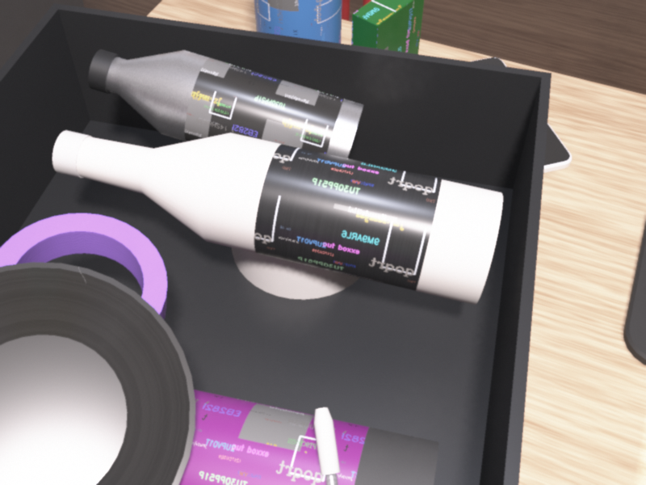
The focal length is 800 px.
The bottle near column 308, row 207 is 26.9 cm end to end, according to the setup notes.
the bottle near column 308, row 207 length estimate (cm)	26.9
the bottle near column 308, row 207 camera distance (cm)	44.9
